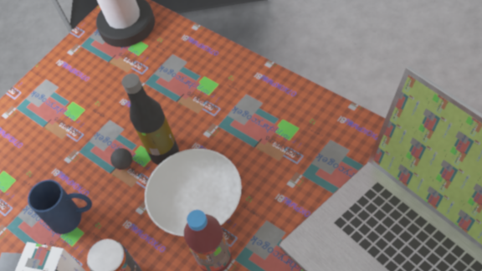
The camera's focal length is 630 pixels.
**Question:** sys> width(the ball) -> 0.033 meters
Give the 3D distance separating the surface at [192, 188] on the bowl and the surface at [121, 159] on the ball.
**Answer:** 0.118 meters

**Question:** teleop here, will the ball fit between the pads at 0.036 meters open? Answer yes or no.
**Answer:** Yes

